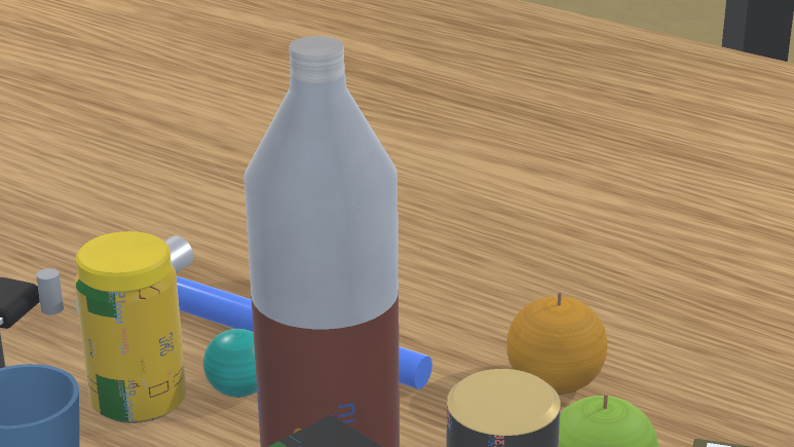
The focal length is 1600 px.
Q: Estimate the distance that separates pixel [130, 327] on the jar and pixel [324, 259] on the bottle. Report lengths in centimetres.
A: Close to 22.1 centimeters.
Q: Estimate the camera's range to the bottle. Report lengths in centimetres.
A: Roughly 90.2 centimeters from the viewpoint.
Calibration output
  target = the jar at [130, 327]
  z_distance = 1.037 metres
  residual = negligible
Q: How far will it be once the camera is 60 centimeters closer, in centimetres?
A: Going by the figure you gave, it's 43.7 centimeters.
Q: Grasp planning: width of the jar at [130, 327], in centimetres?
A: 6.4 centimeters wide.
